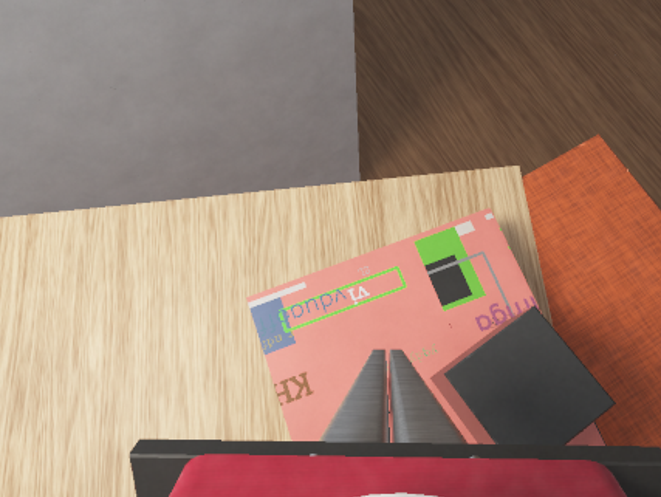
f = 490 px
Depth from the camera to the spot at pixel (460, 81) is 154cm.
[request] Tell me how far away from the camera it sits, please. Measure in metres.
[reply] 1.54 meters
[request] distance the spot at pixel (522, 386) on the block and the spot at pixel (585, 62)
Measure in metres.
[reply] approx. 1.608 meters
